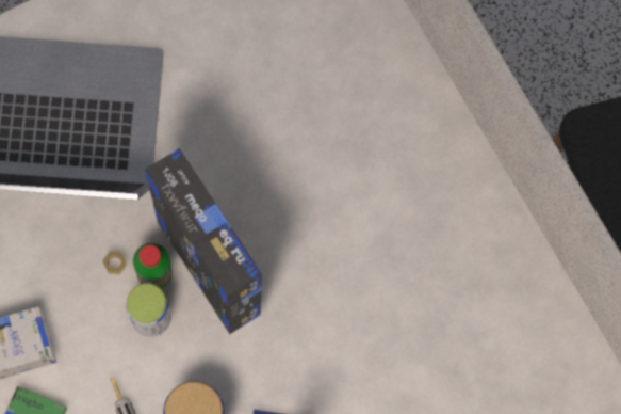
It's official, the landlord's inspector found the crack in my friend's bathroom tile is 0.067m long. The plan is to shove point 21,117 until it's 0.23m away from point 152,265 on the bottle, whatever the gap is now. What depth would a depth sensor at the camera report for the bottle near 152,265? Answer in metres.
2.23m
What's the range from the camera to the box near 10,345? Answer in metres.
2.24m
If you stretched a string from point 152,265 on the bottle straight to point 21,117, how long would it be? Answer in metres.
0.35m
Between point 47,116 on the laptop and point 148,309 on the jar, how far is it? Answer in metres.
0.39m
